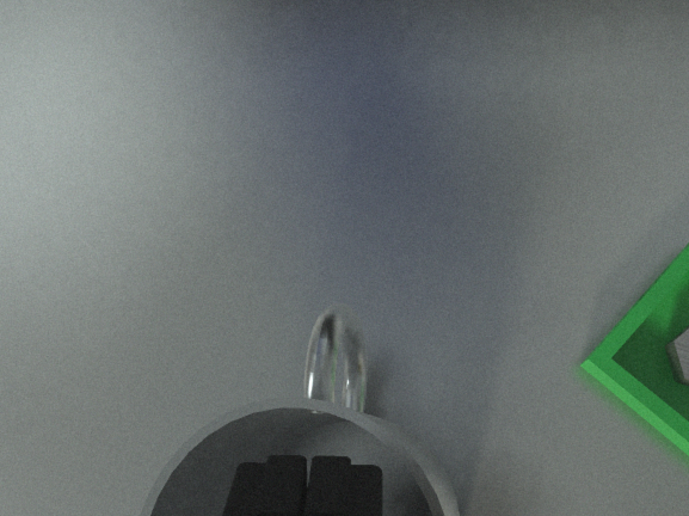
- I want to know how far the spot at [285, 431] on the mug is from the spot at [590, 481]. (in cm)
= 12.5
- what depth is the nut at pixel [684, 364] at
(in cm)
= 25.3
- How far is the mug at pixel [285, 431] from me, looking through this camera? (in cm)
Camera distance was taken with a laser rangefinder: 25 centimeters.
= 25
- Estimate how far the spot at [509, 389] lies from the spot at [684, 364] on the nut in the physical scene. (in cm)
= 6.8
